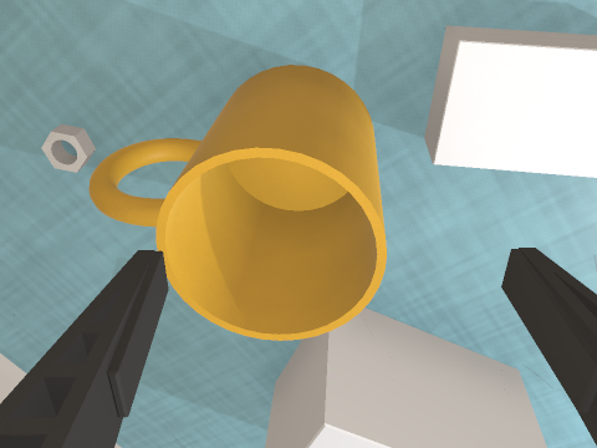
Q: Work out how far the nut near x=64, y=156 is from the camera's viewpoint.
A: 24.7cm
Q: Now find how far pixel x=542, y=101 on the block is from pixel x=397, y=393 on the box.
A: 14.3cm
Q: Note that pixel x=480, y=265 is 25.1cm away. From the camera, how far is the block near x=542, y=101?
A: 18cm
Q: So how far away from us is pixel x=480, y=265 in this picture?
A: 25.1cm
